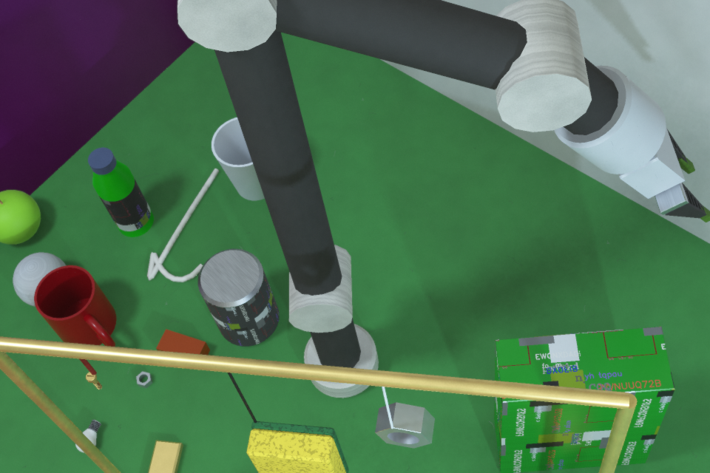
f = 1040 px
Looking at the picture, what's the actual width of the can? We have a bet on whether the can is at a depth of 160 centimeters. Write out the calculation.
Depth: about 114.8 cm
Opposite edges: (210, 312), (267, 283)
Apparent span = sqrt((267 - 210)^2 + (312 - 283)^2) = 64 px
Physical span = depth * apparent span / focal length = 114.8 * 64 / 1040 = 7.1 cm
